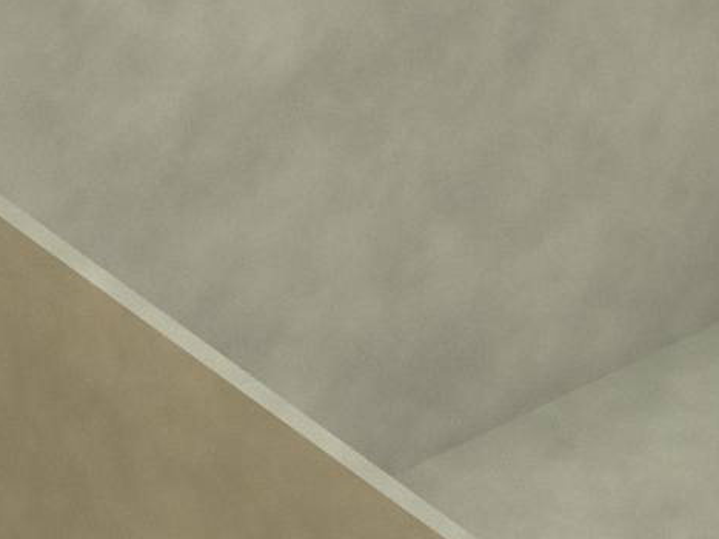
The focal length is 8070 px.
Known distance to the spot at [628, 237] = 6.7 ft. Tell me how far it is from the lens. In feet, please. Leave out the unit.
6.7
